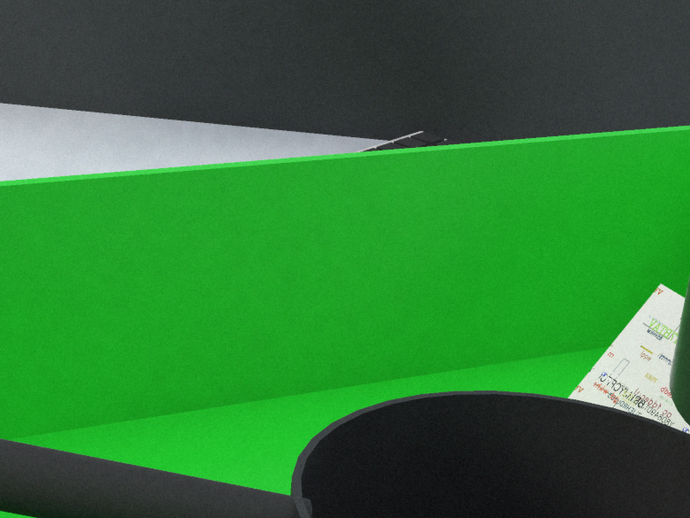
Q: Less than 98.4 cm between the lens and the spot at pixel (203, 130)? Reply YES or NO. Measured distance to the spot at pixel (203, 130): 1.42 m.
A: NO
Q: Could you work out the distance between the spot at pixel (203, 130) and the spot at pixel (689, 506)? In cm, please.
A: approx. 72.2 cm
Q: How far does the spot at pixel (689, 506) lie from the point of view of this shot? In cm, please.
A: approx. 76.9 cm
